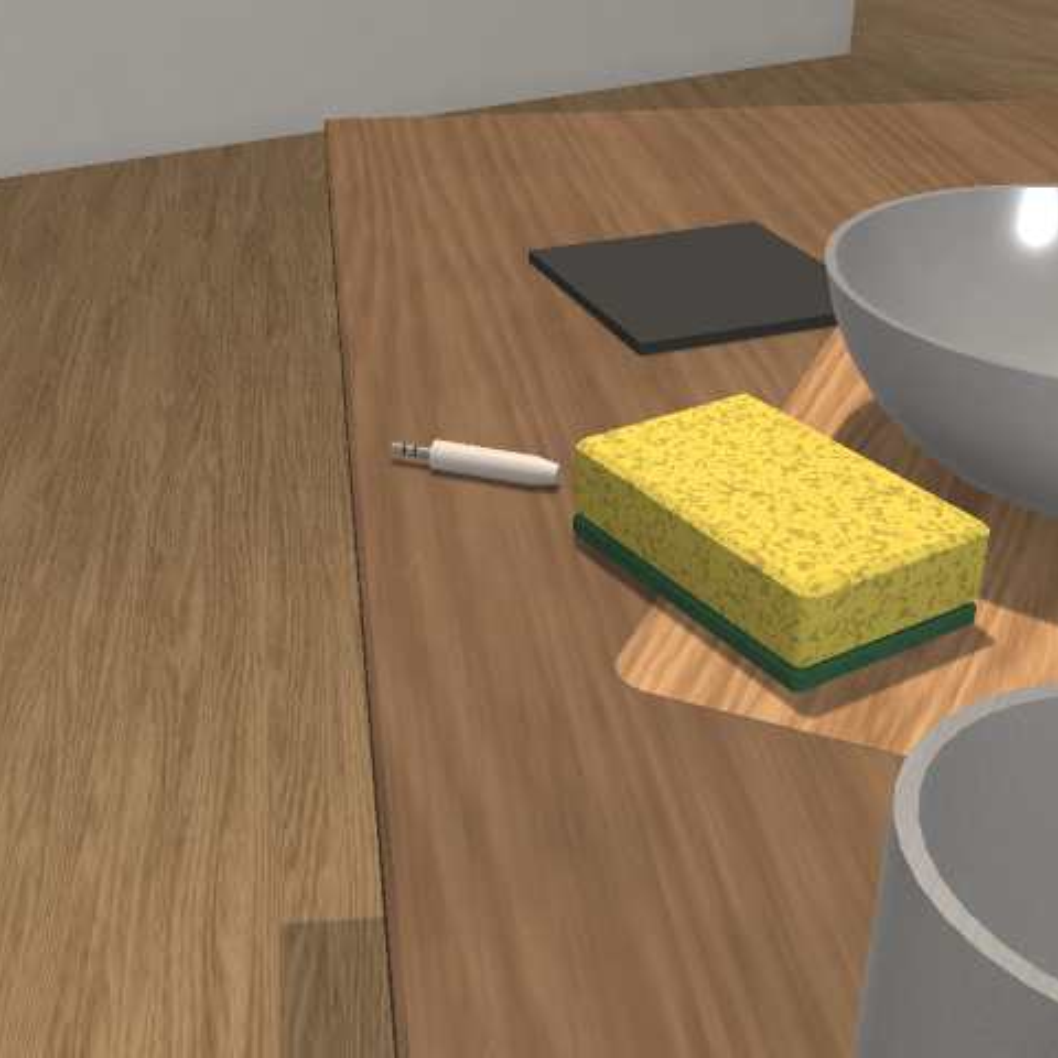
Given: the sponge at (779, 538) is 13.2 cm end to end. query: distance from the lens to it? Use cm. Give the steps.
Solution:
Real size ≈ 13.2 cm (given)
Opposite edges: (584, 441), (940, 635)
Size in pixels = √((940 - 584)² + (635 - 441)²) = 405 px
Focal length ≈ 1620 px
Distance from the camera = focal length · real size / size in pixels = 1620 · 13.2 / 405 = 52.8 cm
